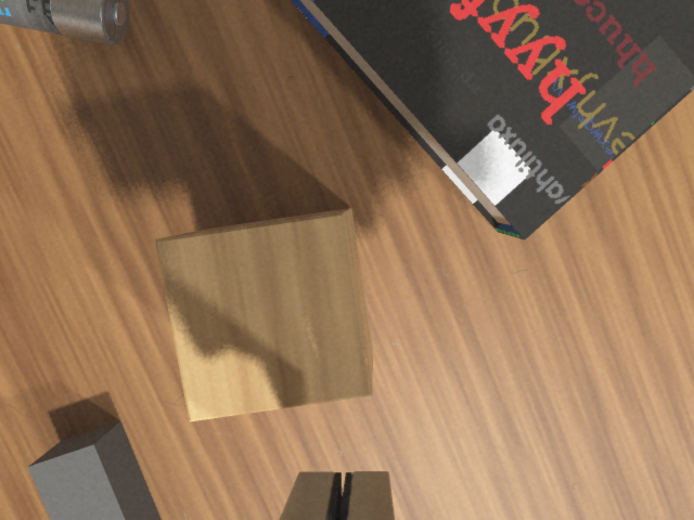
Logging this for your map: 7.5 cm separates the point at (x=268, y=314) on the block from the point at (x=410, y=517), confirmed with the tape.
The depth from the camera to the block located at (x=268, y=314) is 10.7 cm.
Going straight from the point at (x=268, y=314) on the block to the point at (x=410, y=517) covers 7.5 cm.
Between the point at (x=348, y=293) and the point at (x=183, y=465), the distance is 7.5 cm.
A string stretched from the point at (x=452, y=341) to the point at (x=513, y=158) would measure 5.1 cm.
